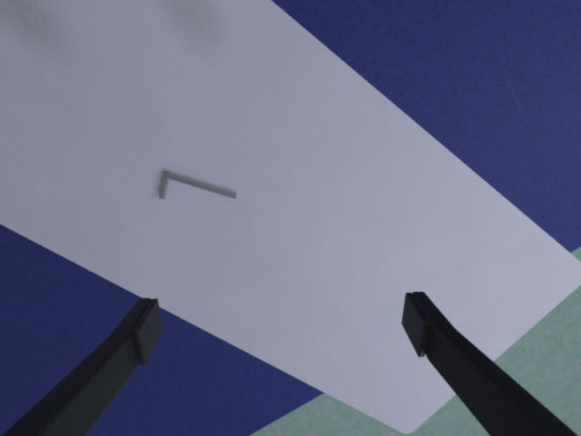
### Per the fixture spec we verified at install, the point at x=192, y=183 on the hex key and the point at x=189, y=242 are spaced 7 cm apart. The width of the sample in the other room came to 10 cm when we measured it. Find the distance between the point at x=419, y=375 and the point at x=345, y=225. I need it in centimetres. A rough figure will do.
25 cm

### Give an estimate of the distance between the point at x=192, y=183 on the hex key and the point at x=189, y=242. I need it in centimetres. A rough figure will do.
7 cm

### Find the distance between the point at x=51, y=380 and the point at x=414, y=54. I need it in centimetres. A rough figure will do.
56 cm

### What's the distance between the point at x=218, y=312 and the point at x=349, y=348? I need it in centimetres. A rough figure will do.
17 cm

